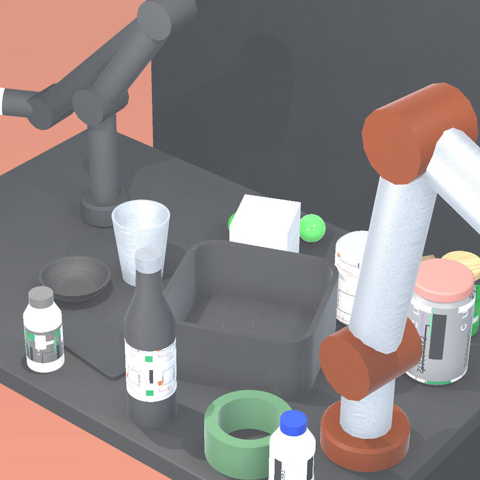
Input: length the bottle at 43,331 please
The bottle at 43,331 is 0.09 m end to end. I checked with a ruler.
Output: 0.09 m
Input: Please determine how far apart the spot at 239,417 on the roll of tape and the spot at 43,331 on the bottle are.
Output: 0.22 m
